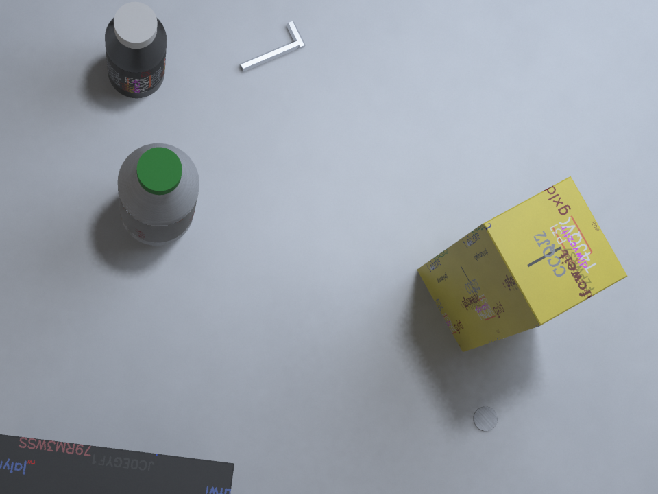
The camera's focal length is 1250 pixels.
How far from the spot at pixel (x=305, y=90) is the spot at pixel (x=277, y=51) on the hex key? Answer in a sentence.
That's roughly 1.5 inches.
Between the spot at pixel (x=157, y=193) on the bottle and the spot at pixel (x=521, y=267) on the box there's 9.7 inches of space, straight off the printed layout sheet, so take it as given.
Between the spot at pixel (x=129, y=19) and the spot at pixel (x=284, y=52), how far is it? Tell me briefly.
6.4 inches
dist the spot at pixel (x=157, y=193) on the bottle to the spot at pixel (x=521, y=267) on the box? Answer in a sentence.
It comes to 9.7 inches.
